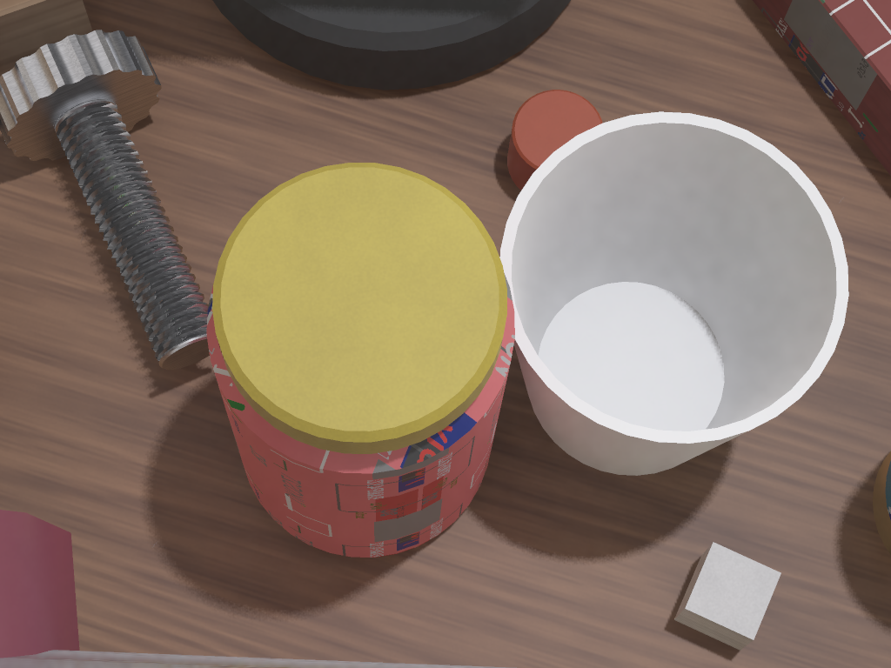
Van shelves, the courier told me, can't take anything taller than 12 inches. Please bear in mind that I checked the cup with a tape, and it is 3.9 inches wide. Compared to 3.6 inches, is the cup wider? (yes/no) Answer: yes
